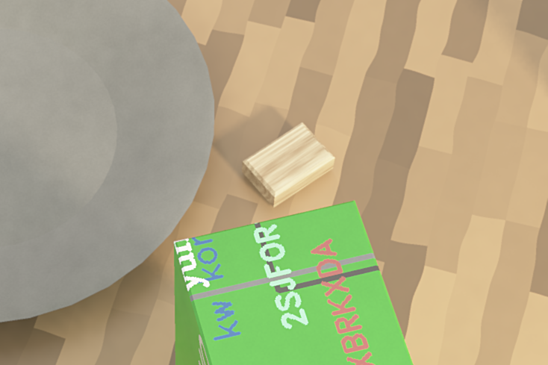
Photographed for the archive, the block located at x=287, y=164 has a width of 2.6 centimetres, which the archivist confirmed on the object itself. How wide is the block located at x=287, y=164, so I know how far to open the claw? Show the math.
Real size = 2.6 cm, as given
No estimate is needed, so the answer is 2.6 cm.
